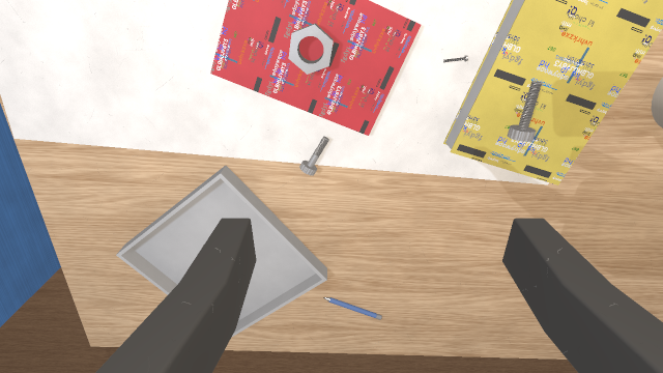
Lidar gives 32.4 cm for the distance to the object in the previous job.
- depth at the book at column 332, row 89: 37.5 cm
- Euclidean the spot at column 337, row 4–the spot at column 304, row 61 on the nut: 6 cm
